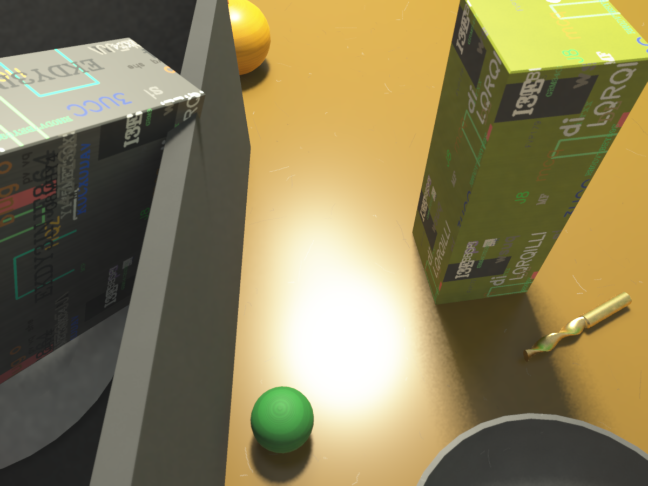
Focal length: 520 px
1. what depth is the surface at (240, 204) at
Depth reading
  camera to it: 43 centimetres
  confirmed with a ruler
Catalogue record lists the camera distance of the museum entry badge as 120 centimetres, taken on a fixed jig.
43 centimetres.
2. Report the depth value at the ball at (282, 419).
31.2 centimetres.
